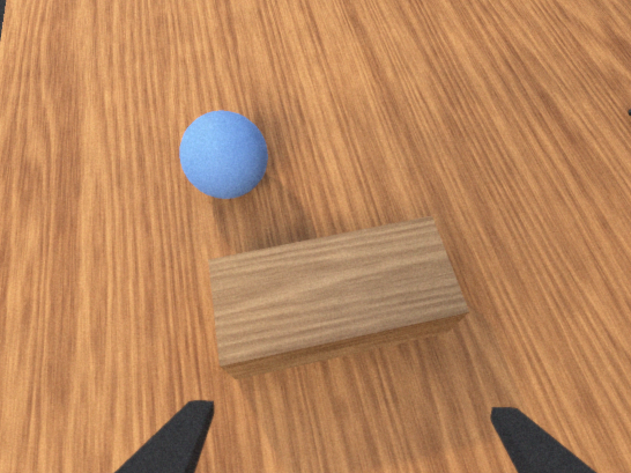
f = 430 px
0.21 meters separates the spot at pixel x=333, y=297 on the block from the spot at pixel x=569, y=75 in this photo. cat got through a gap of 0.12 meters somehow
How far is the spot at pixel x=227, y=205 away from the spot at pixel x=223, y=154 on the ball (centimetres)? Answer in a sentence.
Measured in 3D, the distance from the spot at pixel x=223, y=154 on the ball to the spot at pixel x=227, y=205 is 3.8 cm.
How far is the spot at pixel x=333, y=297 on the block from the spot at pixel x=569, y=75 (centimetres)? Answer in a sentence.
A straight line from the spot at pixel x=333, y=297 on the block to the spot at pixel x=569, y=75 would be 21 cm long.
